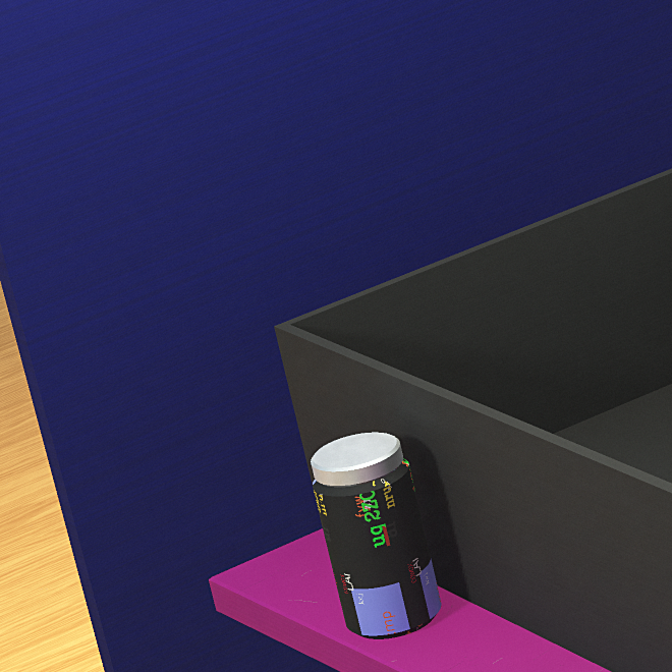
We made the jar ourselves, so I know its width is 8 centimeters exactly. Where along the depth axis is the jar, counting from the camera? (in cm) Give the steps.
Real size ≈ 8.0 cm (from the question)
Edges: (327, 547), (422, 524)
Size in the image = √((422 − 327)² + (547 − 524)²) = 98 px
Focal length ≈ 4320 px
Distance from the camera = focal length × real size / size in the image = 4320 × 8.0 / 98 = 352.7 cm
